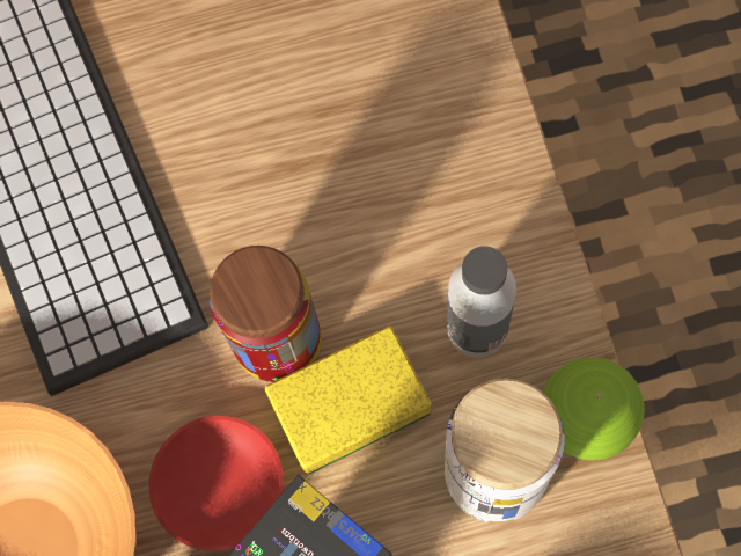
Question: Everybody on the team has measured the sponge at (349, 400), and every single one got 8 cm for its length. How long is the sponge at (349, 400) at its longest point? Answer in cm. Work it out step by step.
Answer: Actual size ≈ 8.0 cm (given)
No estimate is needed, so the answer is 8.0 cm.
